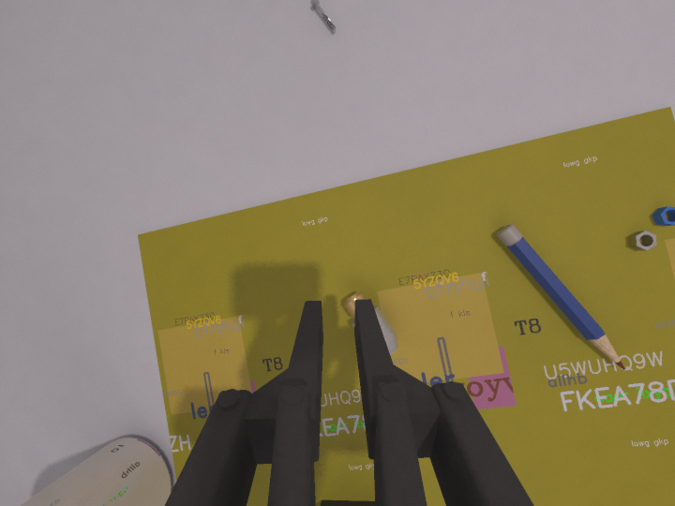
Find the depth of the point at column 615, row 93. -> 15.6 cm
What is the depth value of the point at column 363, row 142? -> 17.7 cm
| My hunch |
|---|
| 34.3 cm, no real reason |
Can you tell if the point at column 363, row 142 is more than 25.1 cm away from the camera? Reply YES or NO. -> NO
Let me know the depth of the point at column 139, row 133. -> 20.4 cm
